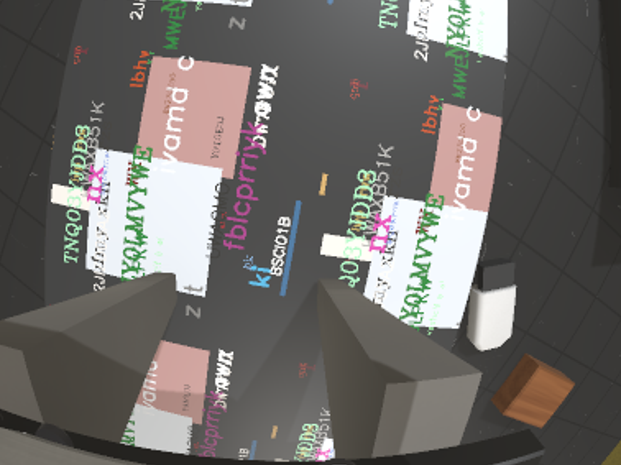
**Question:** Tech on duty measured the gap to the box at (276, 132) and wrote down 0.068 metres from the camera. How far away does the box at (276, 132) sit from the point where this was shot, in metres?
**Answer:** 0.068 metres.

